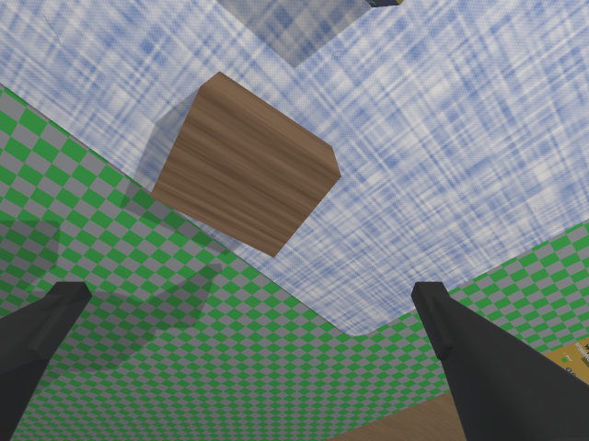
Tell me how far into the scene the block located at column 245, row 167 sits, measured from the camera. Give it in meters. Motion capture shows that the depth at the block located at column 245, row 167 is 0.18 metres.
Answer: 0.18
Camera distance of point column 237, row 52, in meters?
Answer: 0.191
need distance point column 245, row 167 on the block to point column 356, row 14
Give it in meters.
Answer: 0.113
